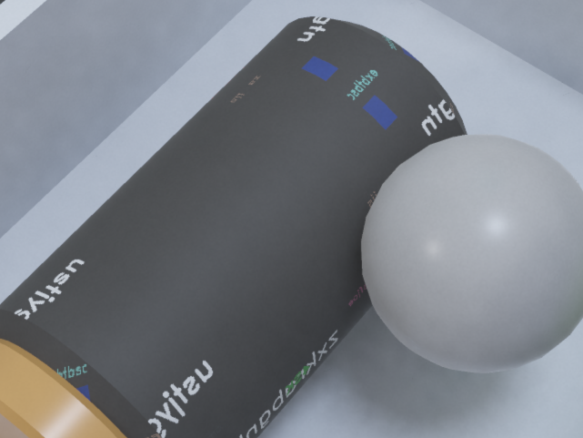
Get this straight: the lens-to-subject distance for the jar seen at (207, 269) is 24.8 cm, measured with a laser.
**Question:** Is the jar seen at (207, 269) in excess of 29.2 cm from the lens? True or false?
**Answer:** False

